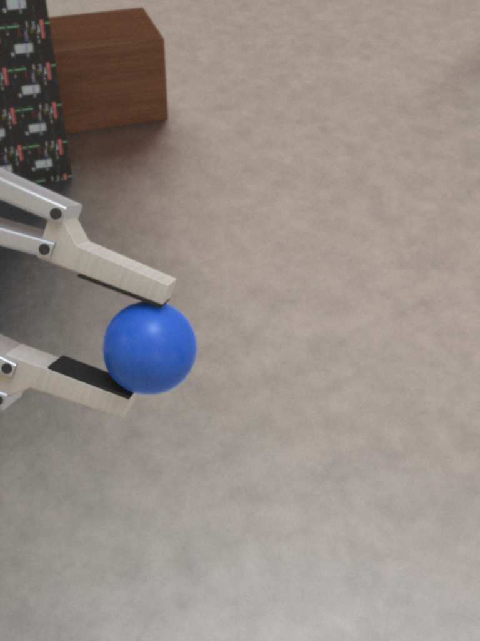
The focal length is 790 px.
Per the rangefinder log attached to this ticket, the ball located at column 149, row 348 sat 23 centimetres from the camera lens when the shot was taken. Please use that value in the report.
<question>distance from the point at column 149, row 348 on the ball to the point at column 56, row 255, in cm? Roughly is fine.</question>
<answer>approximately 4 centimetres</answer>
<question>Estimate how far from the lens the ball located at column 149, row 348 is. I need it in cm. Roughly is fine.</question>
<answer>23 centimetres</answer>
